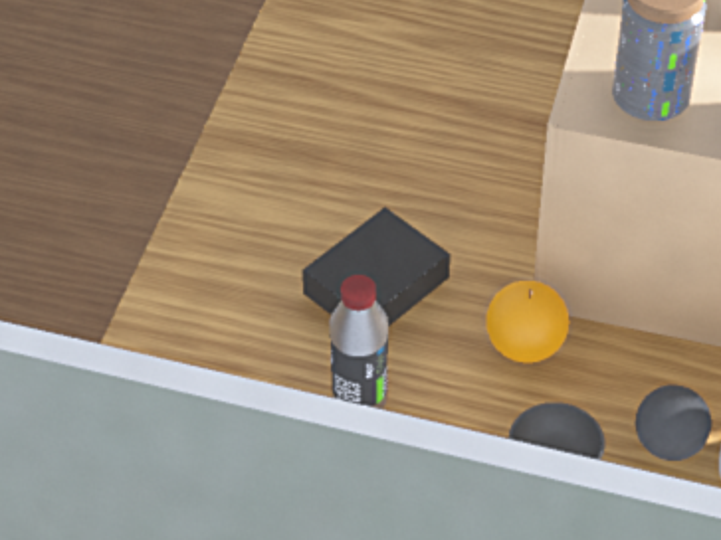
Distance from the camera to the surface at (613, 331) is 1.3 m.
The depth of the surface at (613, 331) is 1.3 m.
